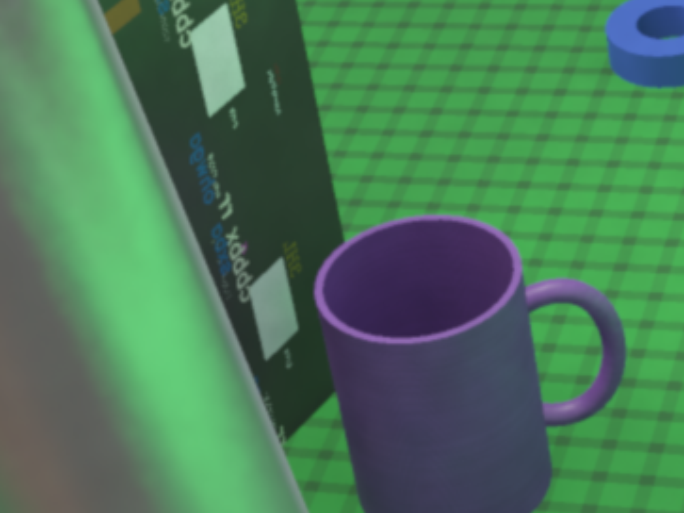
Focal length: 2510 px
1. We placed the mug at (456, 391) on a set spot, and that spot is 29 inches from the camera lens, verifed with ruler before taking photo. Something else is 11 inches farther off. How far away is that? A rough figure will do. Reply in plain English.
That comes to 40 inches.
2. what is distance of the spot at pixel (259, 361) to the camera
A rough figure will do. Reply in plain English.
Depth: 31 inches.
